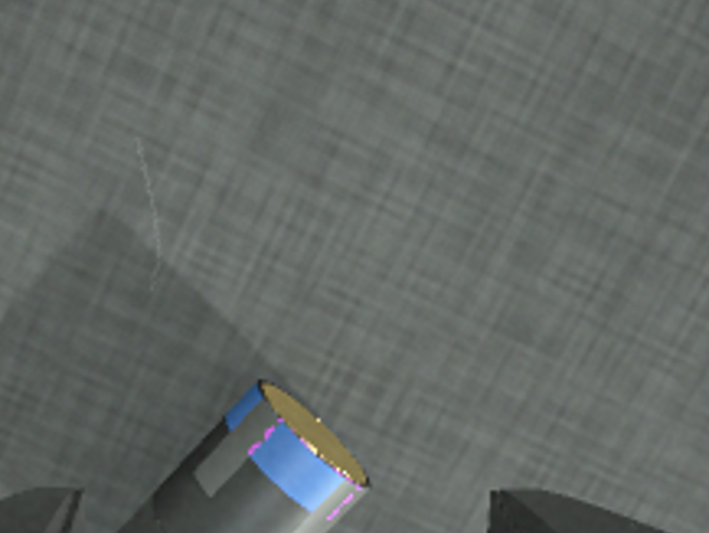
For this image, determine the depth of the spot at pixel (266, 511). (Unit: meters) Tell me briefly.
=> Around 0.188 m.
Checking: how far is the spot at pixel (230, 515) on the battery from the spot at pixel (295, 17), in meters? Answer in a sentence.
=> The distance is about 0.103 m.
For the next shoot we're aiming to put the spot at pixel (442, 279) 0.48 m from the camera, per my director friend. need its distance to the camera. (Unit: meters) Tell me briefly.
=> About 0.22 m from the camera.
